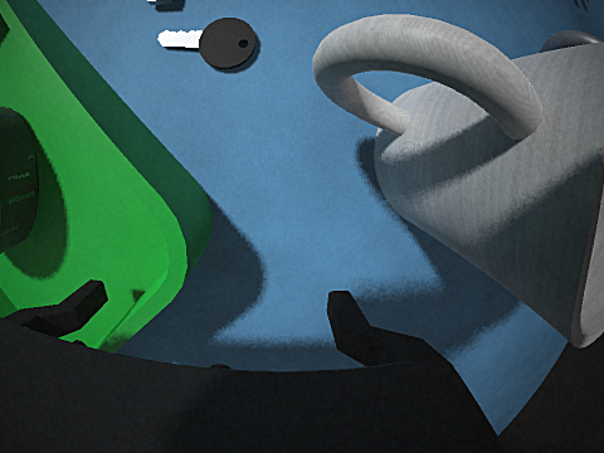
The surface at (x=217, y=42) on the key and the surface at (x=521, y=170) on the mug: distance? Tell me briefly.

10.8 centimetres

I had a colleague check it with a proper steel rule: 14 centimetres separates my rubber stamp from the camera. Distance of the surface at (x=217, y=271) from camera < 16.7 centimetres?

Yep

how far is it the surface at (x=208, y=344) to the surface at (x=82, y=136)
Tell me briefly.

Roughly 12.4 centimetres.

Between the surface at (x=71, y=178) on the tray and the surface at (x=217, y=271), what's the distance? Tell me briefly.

Just about 8.7 centimetres.

